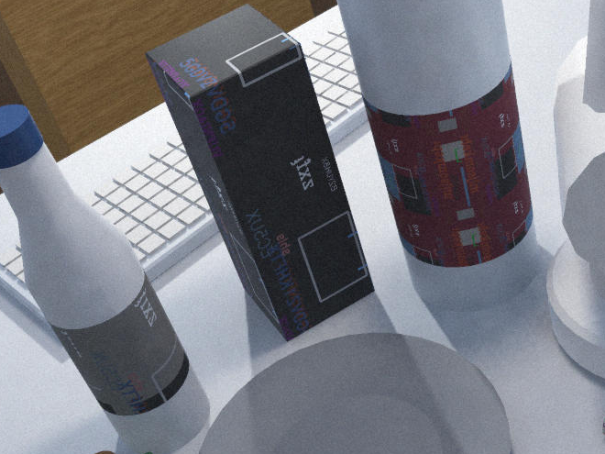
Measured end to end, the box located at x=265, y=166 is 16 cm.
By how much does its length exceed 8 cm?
8 cm.

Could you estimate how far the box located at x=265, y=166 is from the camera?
~46.2 cm.

